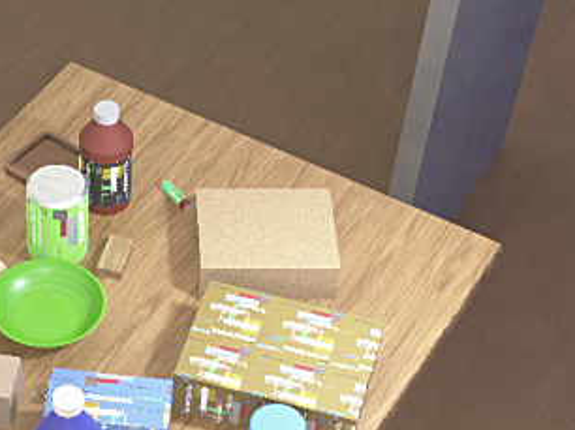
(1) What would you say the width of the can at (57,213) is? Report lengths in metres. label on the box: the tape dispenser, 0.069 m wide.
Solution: about 0.07 m
